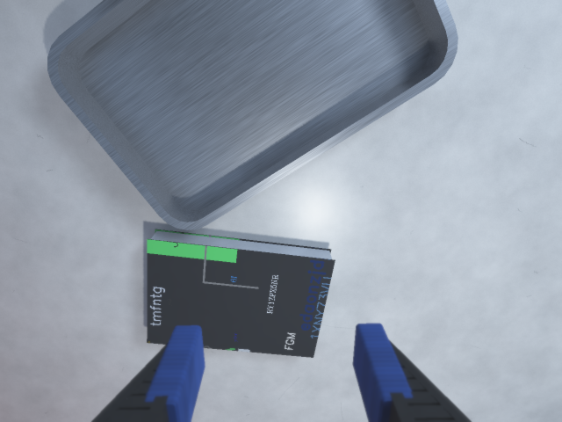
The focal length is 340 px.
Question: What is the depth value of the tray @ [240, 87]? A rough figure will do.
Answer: 30cm

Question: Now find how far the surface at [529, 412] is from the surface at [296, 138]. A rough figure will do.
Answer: 49cm

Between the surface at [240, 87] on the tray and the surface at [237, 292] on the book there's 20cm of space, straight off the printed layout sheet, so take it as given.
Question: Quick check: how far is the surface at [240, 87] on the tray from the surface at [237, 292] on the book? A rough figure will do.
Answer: 20cm

